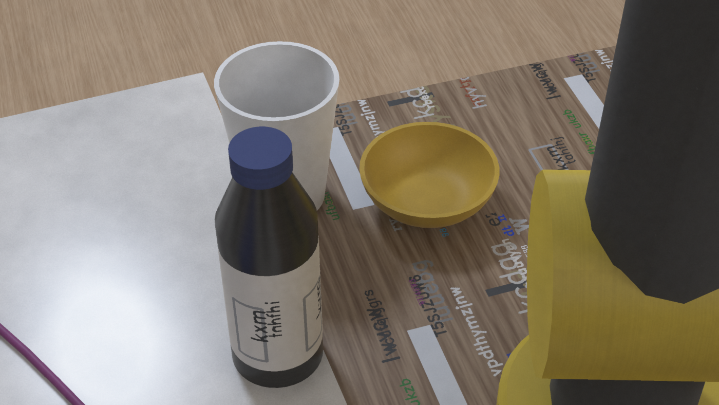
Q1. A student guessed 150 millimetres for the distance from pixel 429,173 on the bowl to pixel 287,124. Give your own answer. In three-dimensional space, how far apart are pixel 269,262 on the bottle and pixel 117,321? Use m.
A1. approx. 0.147 m

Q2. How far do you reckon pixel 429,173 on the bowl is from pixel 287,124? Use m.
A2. approx. 0.132 m

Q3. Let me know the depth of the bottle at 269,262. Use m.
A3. approx. 0.582 m

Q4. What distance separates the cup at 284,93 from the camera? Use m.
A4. approx. 0.738 m

